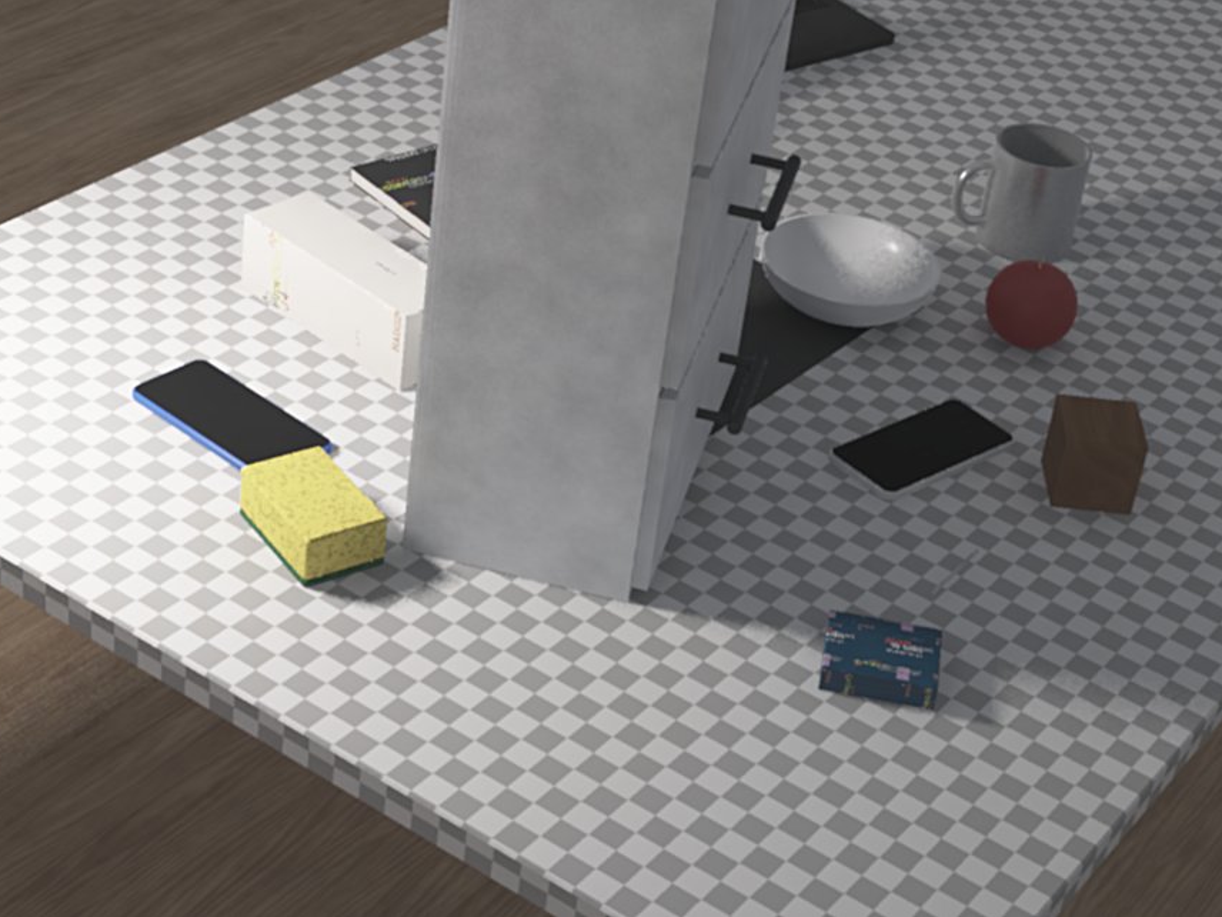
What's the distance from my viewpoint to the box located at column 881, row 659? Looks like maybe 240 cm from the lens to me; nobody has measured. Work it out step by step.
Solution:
Physical size ≈ 7.9 cm
Endpoints: (824, 649), (937, 669)
Size in pixels = sqrt((937 - 824)^2 + (669 - 649)^2) = 115 px
Focal length ≈ 2590 px
Depth = focal length * physical size / size in pixels = 2590 * 7.9 / 115 = 177.9 cm
